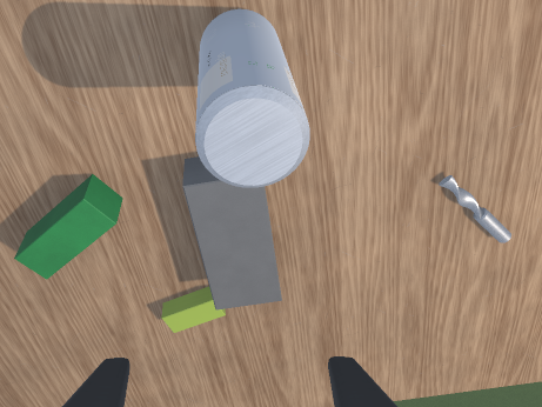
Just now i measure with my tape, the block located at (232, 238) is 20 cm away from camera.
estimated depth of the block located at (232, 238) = 20 cm.
